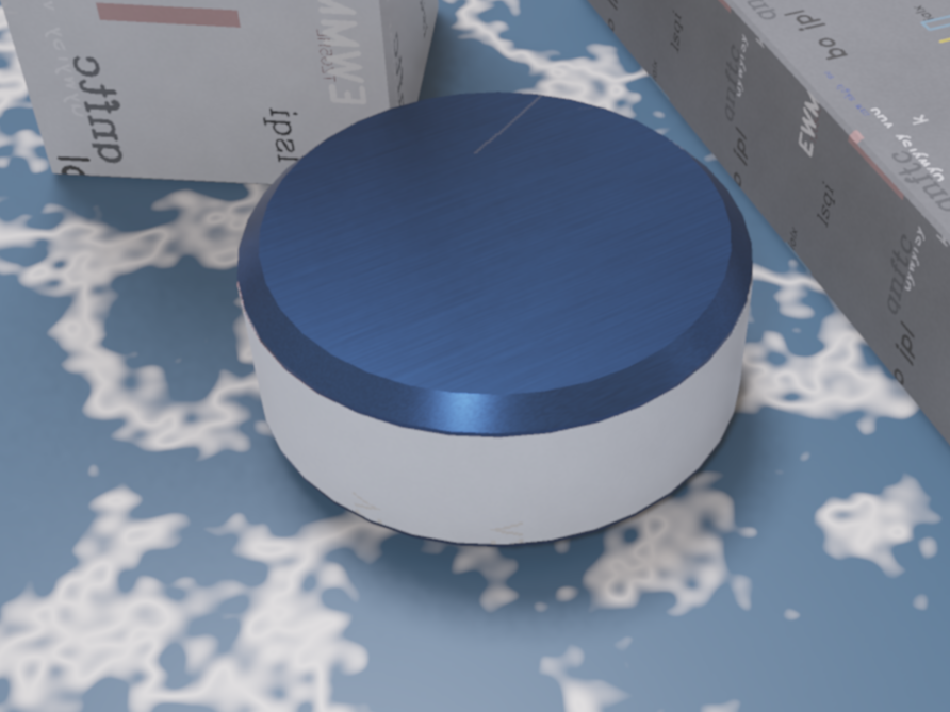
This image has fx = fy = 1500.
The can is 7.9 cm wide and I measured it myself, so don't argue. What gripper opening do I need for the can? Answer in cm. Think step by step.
Physical size = 7.9 cm, as given
No estimate is needed, so the answer is 7.9 cm.
